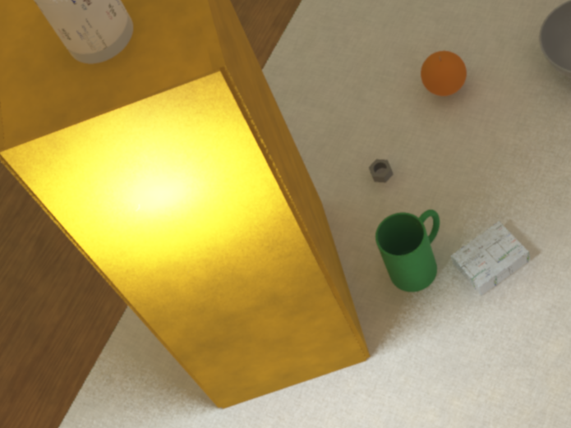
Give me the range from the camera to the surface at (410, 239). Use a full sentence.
Along the camera's viewing axis, the surface at (410, 239) is 1593 millimeters out.
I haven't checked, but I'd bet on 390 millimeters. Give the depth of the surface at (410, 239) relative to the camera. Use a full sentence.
The range from the camera to the surface at (410, 239) is 1593 millimeters.
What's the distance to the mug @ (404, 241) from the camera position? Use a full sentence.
The mug @ (404, 241) has a depth from the camera of 1597 millimeters.
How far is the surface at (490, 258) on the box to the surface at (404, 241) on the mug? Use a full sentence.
The vector from the surface at (490, 258) on the box to the surface at (404, 241) on the mug has a length of 128 millimeters.
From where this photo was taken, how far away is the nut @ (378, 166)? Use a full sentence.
Along the camera's viewing axis, the nut @ (378, 166) is 1704 millimeters out.
